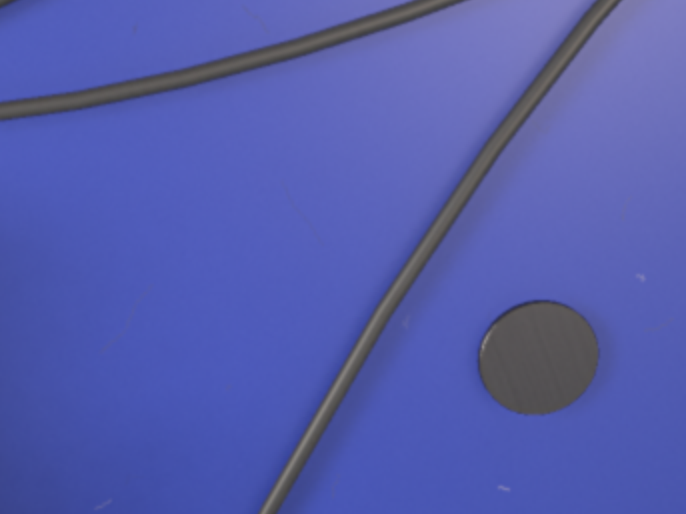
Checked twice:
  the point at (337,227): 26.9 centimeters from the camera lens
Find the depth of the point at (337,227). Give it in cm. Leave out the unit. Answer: 26.9
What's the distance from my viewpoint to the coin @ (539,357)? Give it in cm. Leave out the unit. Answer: 28.2
